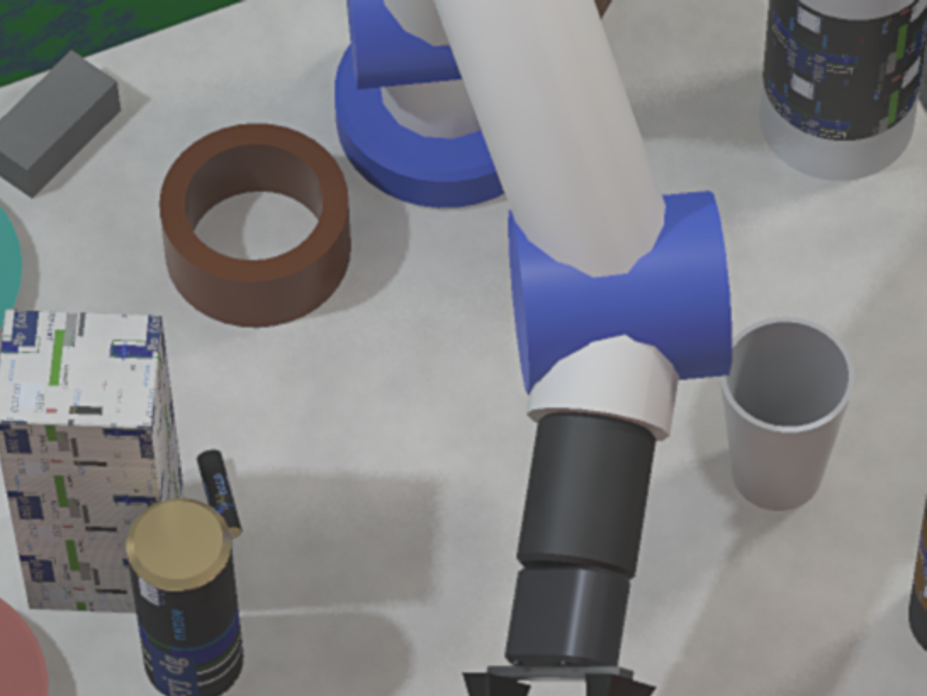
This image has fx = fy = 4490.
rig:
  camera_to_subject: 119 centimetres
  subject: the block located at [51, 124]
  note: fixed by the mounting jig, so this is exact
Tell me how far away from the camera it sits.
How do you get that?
Depth ~ 119.0 cm (given)
There's nothing to calculate: the depth is 119.0 cm.
